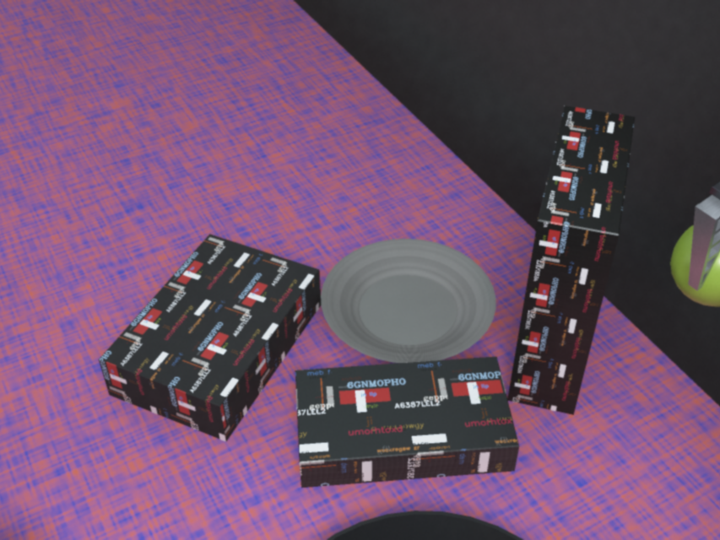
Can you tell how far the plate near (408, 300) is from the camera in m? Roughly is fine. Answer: 0.91 m
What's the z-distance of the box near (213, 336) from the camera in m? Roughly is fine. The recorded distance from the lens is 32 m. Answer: I think there's been a mix-up: it looks like 0.82 m, not 32 m.
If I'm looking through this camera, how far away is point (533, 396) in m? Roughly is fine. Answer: 0.81 m
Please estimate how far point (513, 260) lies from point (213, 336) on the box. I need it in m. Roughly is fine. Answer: 0.33 m
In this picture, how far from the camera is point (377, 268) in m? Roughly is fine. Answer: 0.94 m
